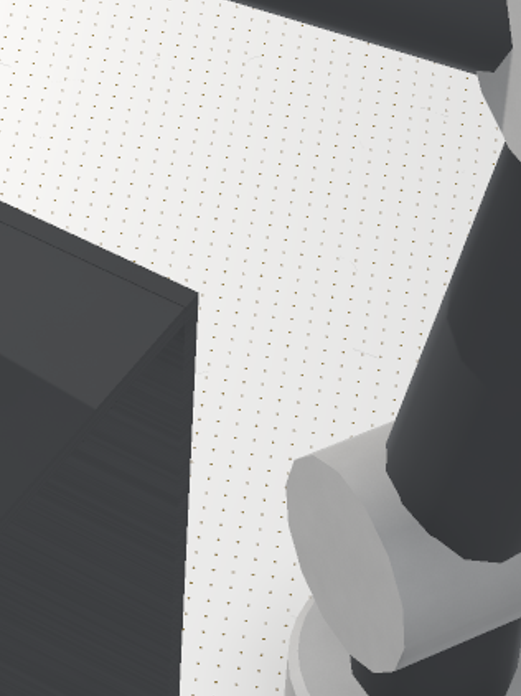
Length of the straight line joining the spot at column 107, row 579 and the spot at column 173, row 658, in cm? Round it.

It comes to 4 cm.

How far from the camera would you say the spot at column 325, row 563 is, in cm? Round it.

128 cm, roughly.

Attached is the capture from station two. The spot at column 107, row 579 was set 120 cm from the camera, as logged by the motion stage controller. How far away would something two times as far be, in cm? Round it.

That would be 240 cm.

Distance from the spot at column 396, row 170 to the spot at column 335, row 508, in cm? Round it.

Straight line: 37 cm.

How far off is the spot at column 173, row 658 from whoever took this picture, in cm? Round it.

It's 121 cm away.

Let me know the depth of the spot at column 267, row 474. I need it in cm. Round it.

That's 143 cm.

